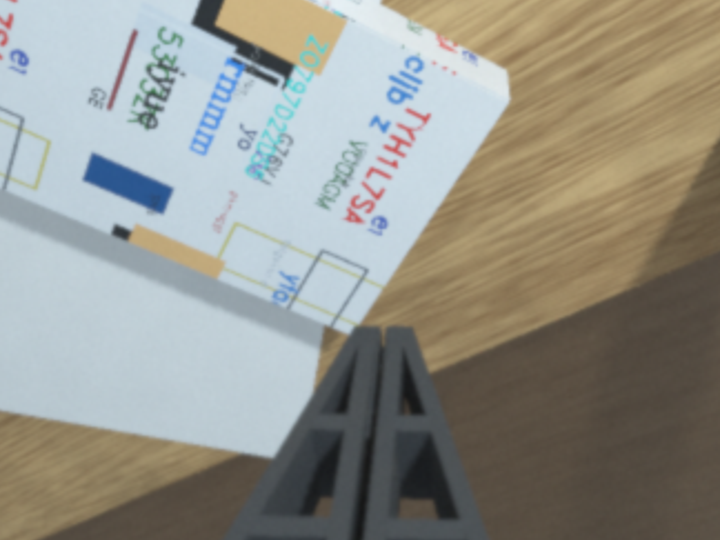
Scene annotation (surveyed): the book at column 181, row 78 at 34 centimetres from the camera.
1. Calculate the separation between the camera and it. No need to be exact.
34 centimetres from the camera.
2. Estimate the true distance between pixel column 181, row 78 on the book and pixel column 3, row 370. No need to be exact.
It comes to 29 centimetres.
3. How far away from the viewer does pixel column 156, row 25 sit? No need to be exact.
The depth is 32 centimetres.
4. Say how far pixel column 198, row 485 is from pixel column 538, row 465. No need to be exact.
I get 79 centimetres.
